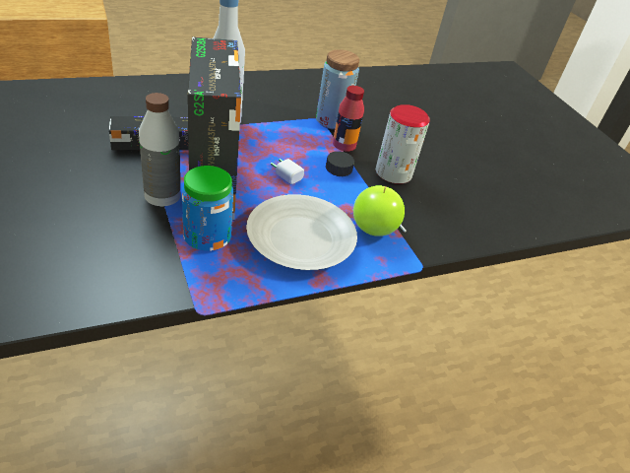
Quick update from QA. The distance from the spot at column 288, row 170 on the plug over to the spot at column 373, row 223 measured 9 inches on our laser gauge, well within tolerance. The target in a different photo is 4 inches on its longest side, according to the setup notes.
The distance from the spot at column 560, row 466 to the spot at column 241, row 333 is 49 inches.
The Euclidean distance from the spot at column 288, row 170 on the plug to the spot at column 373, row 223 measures 9 inches.
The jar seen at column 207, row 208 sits 36 inches from the camera.
